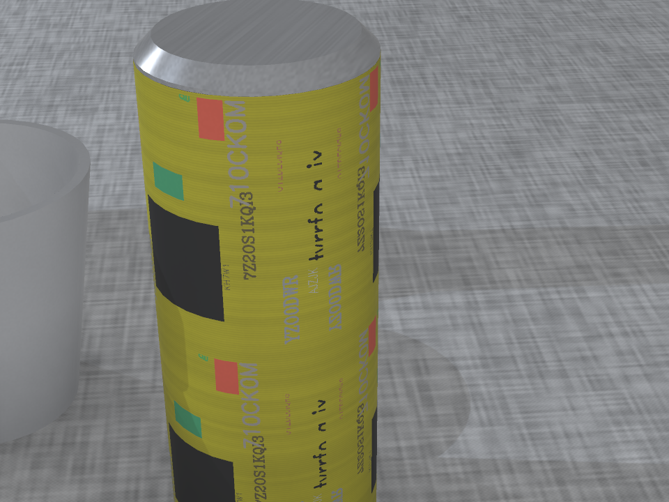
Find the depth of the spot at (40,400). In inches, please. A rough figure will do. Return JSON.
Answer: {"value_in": 14}
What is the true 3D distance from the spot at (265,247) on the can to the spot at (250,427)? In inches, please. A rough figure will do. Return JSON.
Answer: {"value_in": 2}
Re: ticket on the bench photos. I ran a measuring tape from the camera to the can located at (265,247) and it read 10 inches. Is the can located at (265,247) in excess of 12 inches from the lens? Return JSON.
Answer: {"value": false}
